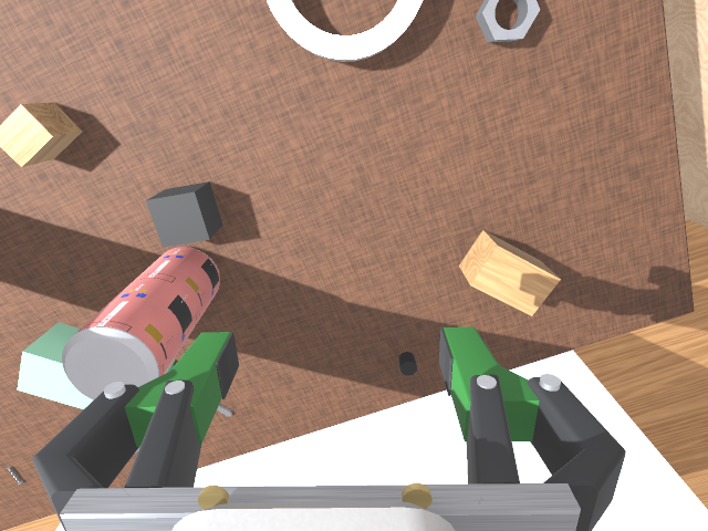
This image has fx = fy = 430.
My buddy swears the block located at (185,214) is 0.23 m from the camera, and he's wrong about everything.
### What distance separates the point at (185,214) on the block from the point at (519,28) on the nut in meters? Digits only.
0.26

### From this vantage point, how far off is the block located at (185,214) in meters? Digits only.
0.31

